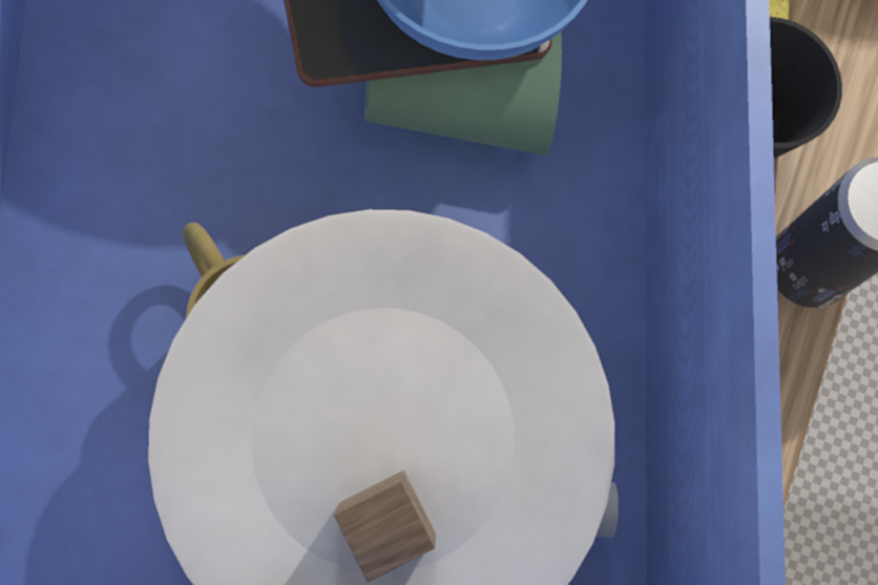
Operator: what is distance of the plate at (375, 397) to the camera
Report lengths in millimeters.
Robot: 823
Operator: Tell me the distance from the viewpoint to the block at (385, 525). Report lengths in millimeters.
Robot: 781
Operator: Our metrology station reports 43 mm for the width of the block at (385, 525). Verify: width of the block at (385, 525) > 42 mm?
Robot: yes
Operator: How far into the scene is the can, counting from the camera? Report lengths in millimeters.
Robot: 905
